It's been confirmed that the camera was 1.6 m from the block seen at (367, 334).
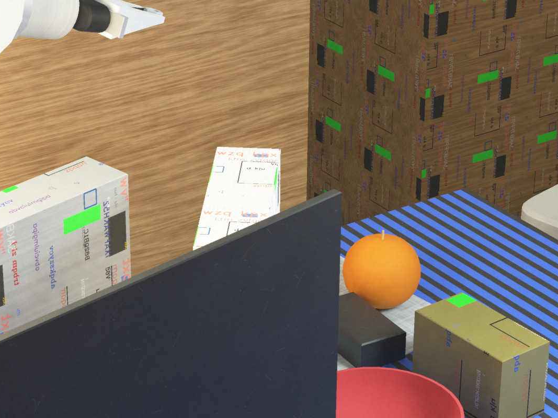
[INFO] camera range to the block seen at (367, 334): 1.6 m.
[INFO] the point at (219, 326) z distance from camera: 1.1 m.
